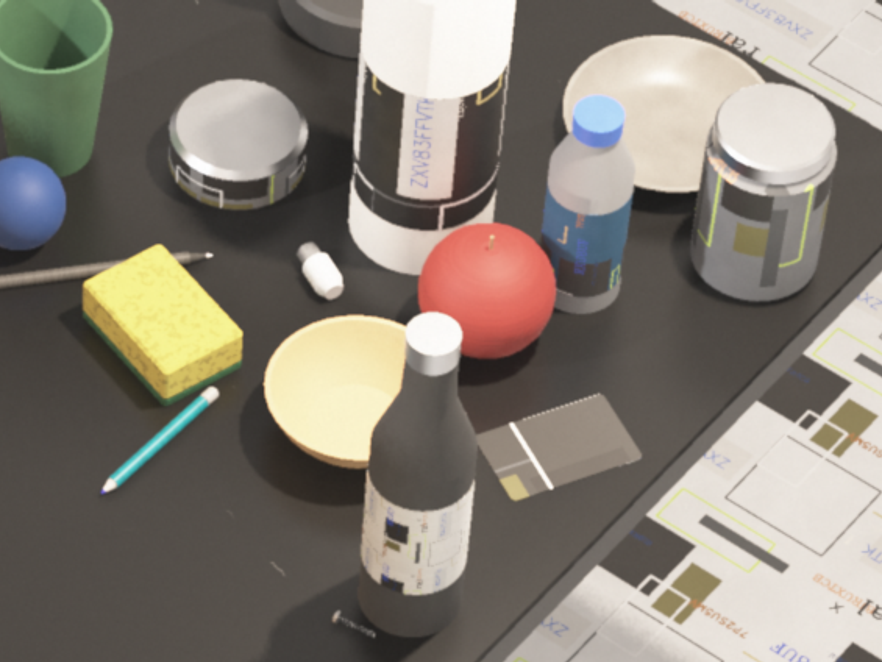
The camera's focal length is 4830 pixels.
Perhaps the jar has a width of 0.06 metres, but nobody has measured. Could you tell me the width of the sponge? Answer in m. 0.06 metres
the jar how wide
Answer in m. 0.08 metres
